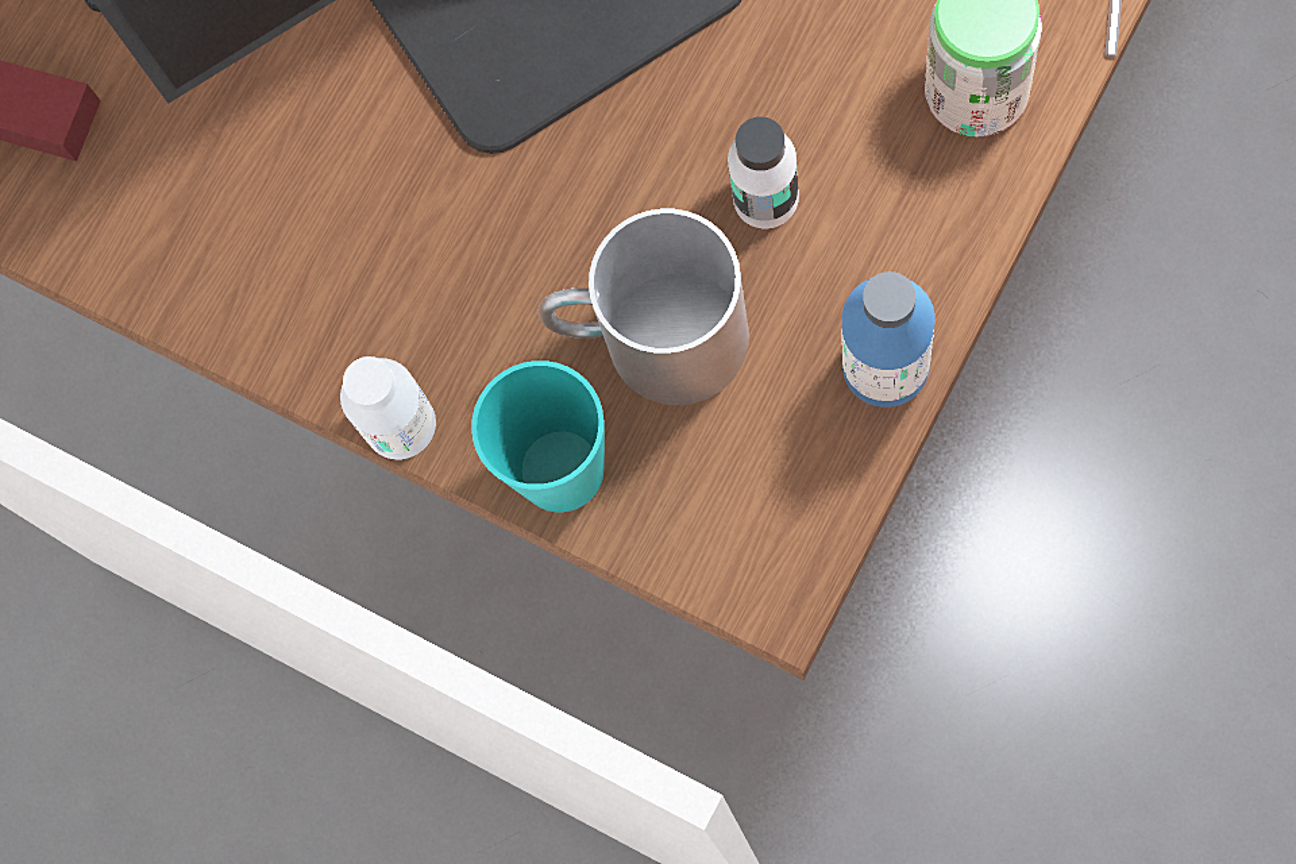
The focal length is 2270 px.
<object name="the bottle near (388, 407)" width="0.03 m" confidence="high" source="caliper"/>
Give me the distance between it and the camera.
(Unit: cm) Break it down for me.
Real size = 3.0 cm (from the question)
Edges: (355, 427), (417, 386)
Apparent size = sqrt((417 - 355)**2 + (427 - 386)**2) = 74 px
Distance from the camera = focal length * real size / apparent size = 2270 * 3.0 / 74 = 92.0 cm
